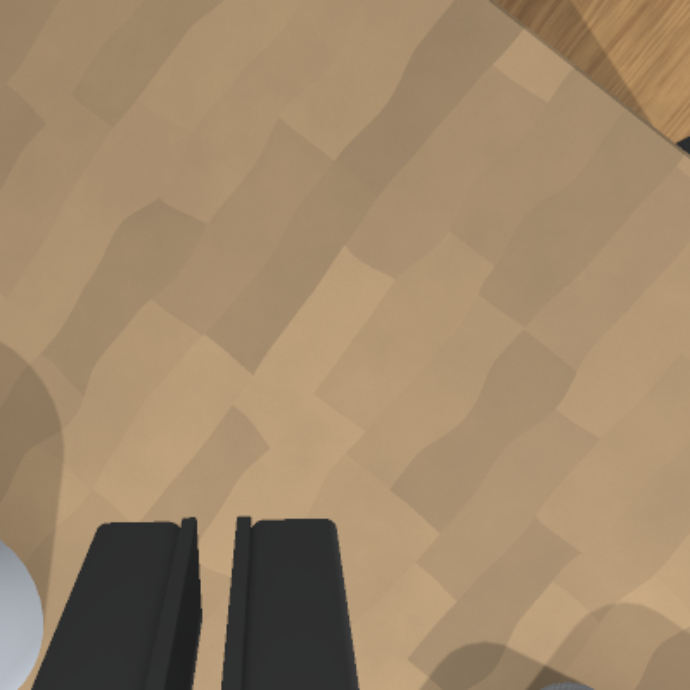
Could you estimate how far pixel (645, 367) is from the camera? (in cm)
33.3
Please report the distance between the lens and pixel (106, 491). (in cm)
33.7
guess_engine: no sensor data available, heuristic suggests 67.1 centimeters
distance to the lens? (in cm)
33.7
